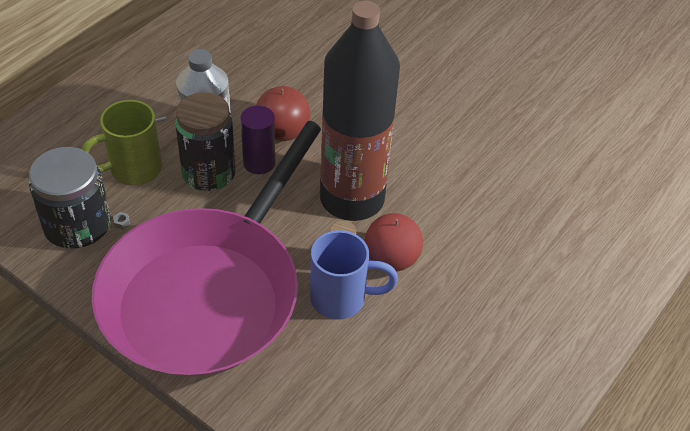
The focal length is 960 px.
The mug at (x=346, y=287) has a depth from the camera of 111.1 cm.
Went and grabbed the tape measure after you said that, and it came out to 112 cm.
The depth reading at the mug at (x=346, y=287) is 112 cm.
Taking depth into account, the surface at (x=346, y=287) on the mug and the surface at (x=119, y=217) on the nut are 33.3 cm apart.
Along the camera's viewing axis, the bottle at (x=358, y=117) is 112.5 cm out.
